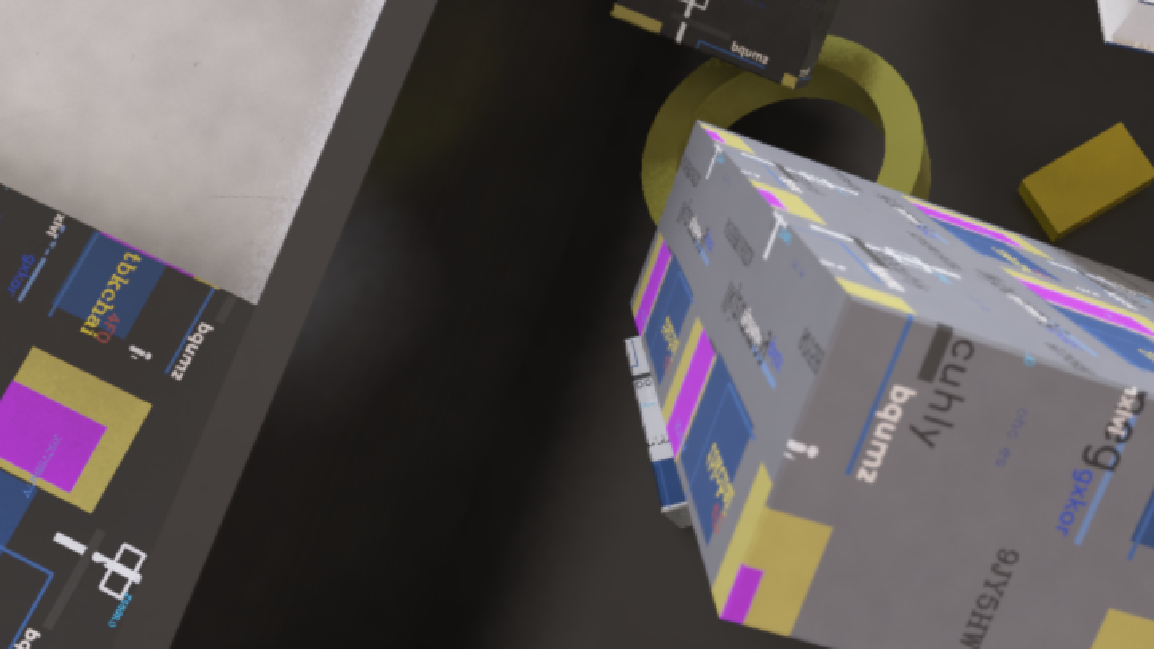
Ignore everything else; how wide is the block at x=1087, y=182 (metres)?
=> I'd put it at 0.028 m.
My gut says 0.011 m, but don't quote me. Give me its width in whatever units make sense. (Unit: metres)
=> I'd put it at 0.028 m.
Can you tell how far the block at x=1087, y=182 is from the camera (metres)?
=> I'd say 0.563 m.
